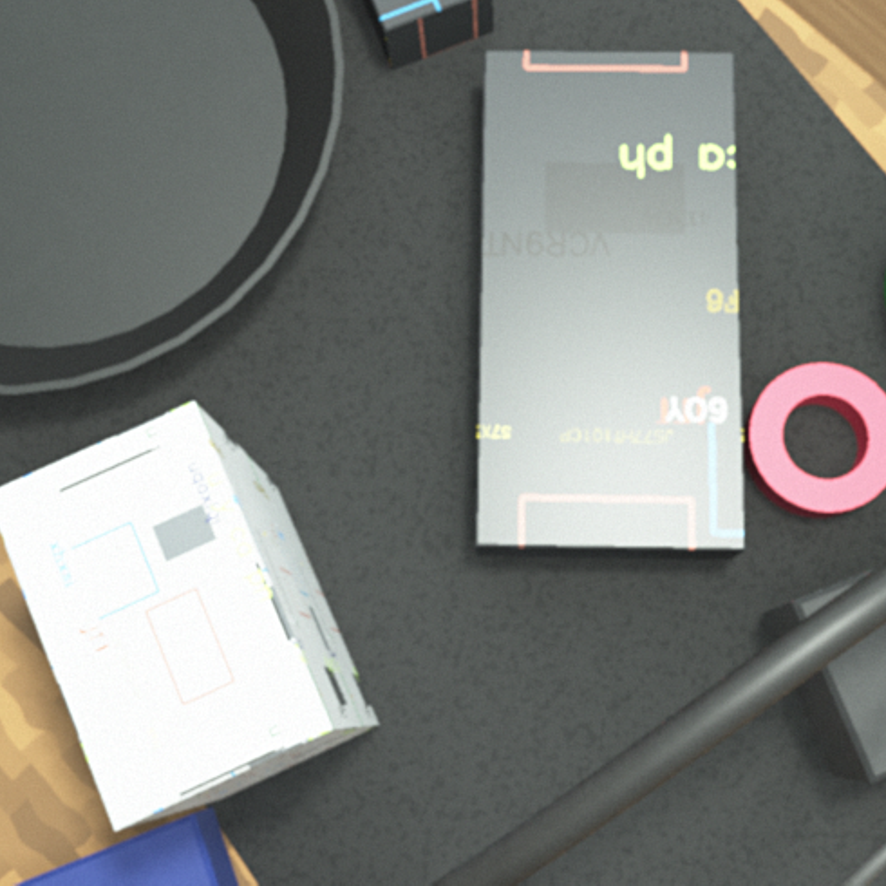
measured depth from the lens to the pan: 62cm.
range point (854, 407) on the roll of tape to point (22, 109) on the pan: 35cm.
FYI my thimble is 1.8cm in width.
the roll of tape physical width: 6cm.
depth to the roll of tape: 57cm.
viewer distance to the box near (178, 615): 42cm.
